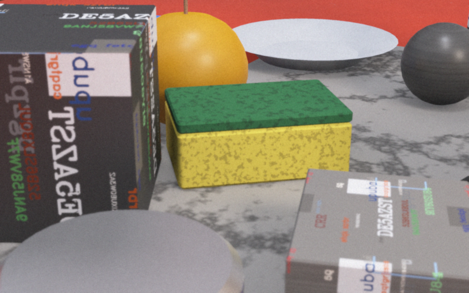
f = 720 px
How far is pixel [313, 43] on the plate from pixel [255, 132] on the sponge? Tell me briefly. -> My estimate is 29.7 cm.
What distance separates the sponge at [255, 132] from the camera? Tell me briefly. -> 37 cm from the camera.
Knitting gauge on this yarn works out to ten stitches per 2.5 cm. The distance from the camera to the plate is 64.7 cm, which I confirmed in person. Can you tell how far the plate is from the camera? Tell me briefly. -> The stated value is 64.7 cm.
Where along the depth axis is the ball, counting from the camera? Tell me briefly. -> That's 47 cm.
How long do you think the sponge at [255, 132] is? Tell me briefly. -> 10.3 cm end to end.
